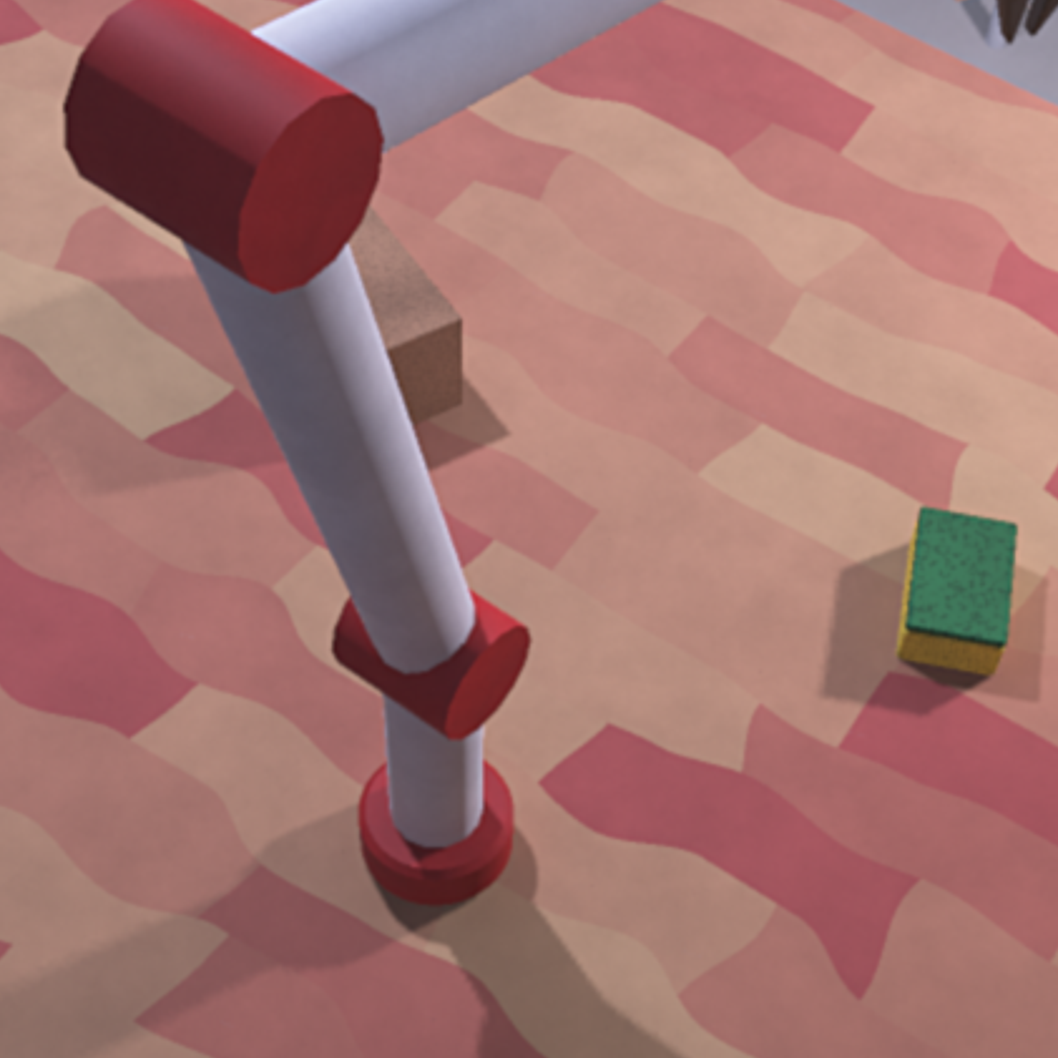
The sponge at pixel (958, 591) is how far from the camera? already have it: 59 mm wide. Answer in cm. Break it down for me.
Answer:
Actual size: about 5.9 cm, as given
Edges: (906, 582), (1010, 599)
Apparent size = sqrt((1010 - 906)^2 + (599 - 582)^2) = 105 px
Focal length: about 1970 px
Depth = focal length * actual size / apparent size = 1970 * 5.9 / 105 = 110.7 cm
